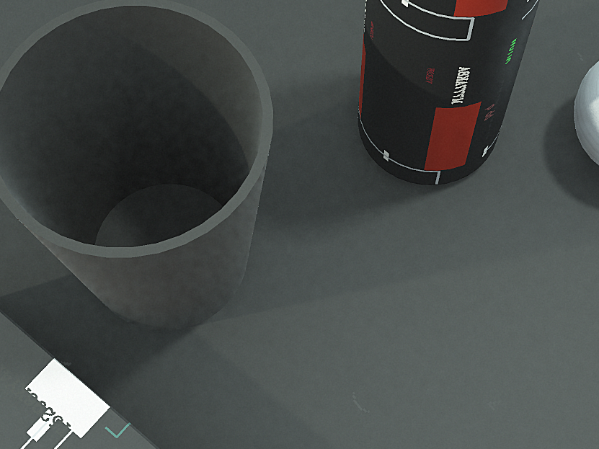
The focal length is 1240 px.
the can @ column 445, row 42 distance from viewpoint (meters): 0.364
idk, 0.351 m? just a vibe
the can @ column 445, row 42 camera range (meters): 0.364
